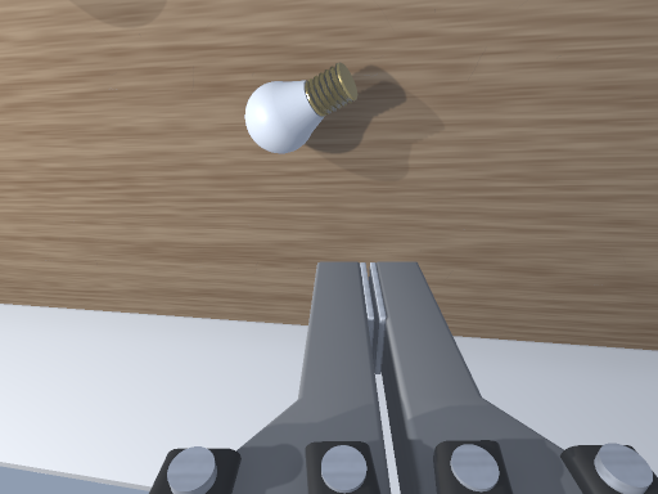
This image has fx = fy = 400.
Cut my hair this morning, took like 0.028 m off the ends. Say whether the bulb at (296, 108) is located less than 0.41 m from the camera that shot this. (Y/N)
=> Y.
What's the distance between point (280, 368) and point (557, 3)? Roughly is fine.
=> 0.44 m.
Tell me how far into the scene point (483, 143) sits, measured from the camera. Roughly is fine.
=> 0.29 m.
